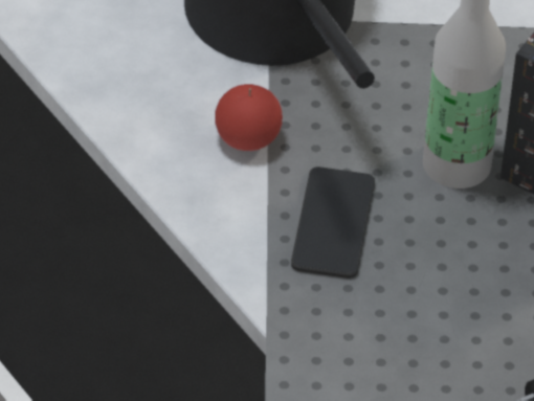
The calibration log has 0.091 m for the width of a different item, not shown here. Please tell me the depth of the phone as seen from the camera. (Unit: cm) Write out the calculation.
Real size ~ 7.1 cm
Edges: (300, 216), (365, 228)
Size in the image = sqrt((365 - 300)**2 + (228 - 216)**2) = 66 px
Focal length ~ 3880 px
Distance from the camera = focal length * real size / size in the image = 3880 * 7.1 / 66 = 417.4 cm
